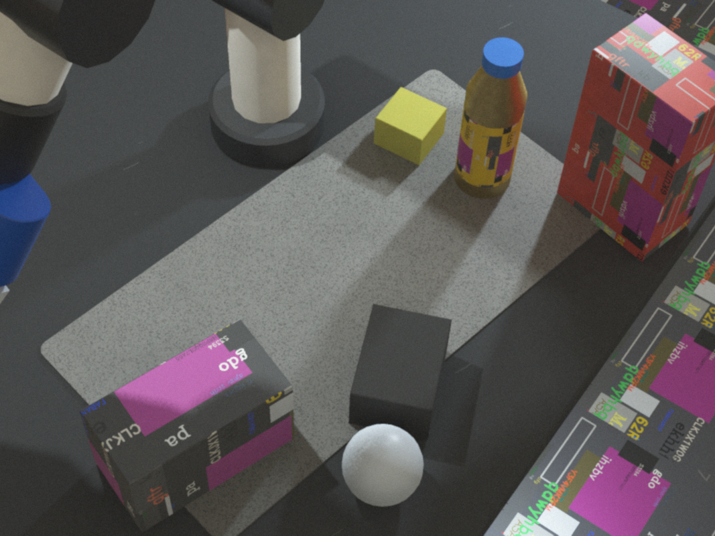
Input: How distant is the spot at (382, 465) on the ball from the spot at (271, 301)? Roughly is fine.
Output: 19 centimetres
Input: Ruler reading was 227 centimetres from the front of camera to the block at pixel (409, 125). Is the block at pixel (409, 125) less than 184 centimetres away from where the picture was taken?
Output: no
